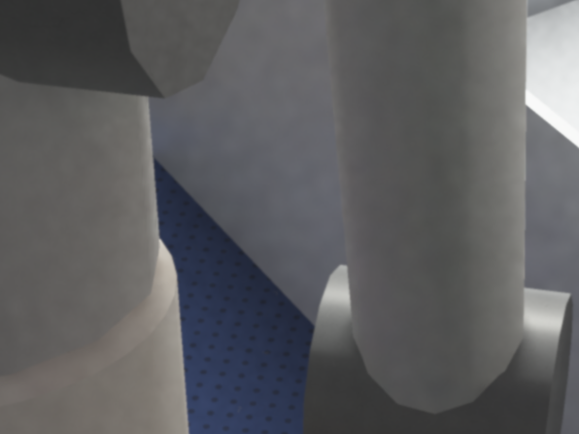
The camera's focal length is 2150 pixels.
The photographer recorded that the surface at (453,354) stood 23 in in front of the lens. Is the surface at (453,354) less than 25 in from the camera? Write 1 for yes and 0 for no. 1
